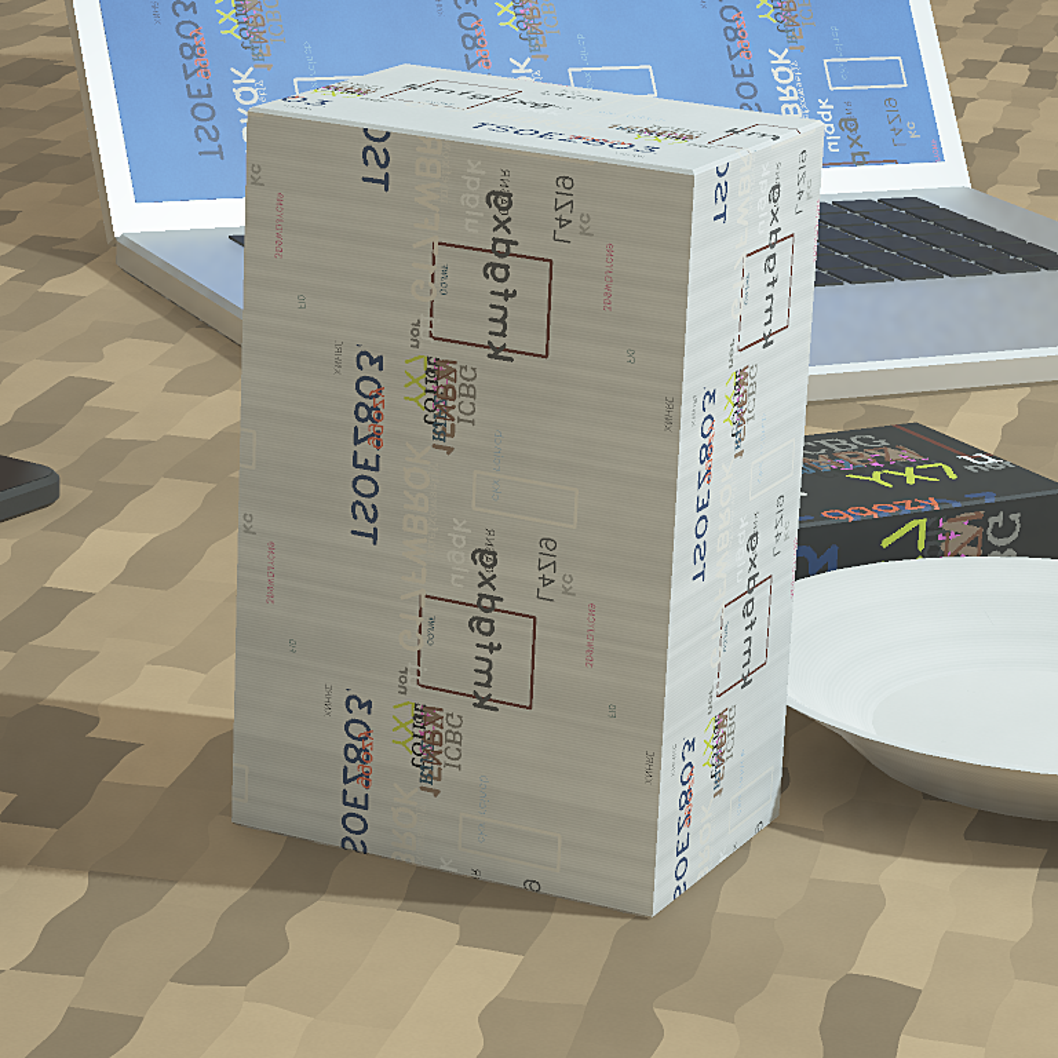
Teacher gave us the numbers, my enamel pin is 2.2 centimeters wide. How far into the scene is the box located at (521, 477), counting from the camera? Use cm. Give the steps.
True span ≈ 11.3 cm
Endpoints: (239, 471), (797, 509)
Span in pixels = √((797 − 239)² + (509 − 471)²) = 559 px
Focal length ≈ 3770 px
Distance from the camera = focal length × true span / span in pixels = 3770 × 11.3 / 559 = 76.2 cm
